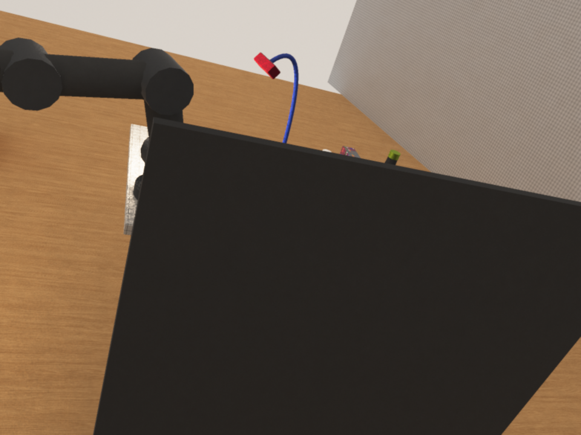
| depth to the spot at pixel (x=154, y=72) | 1.04 m |
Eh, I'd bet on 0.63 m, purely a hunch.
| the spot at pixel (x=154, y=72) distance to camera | 1.04 m |
